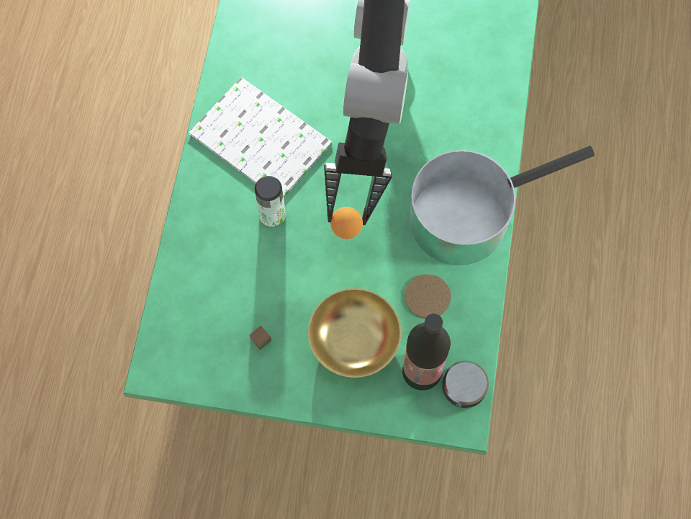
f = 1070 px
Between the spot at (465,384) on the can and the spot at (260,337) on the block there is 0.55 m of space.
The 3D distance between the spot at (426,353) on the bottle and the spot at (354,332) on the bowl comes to 0.36 m.
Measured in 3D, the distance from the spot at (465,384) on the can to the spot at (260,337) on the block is 0.55 m.
